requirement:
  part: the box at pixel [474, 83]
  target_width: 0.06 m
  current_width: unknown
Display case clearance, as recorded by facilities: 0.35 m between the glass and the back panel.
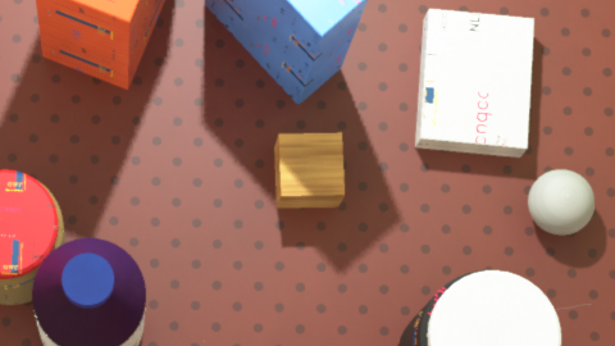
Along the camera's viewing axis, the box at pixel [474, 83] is 1.43 m out.
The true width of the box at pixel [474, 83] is 0.07 m.
